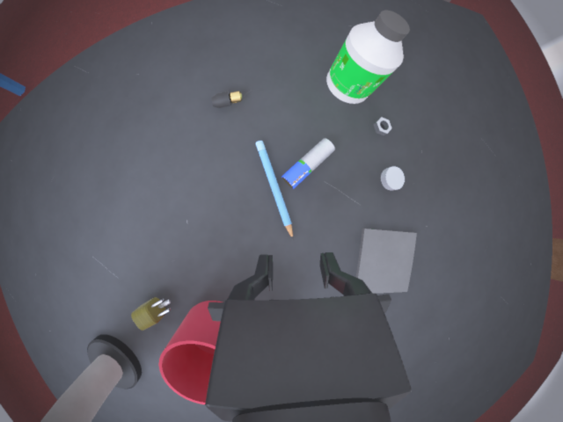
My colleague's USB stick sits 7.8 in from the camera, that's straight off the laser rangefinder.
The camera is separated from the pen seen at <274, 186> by 9.8 in.
